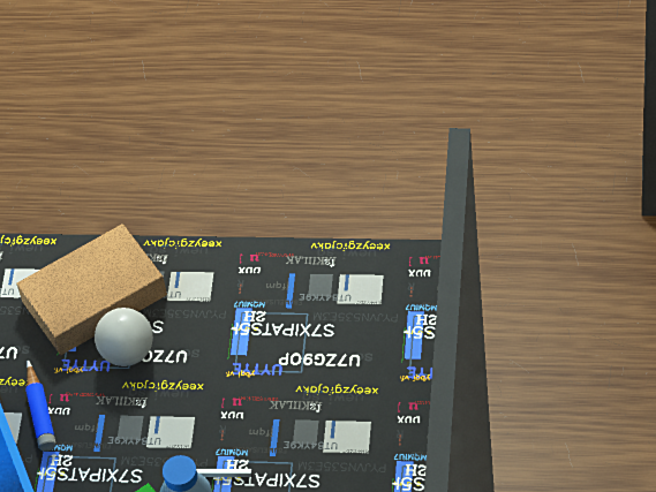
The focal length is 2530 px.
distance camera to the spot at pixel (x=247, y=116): 11.8 feet
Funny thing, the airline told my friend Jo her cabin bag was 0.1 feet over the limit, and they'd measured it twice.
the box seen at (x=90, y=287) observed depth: 8.2 feet
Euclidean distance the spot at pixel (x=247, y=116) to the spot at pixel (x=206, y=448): 4.1 feet
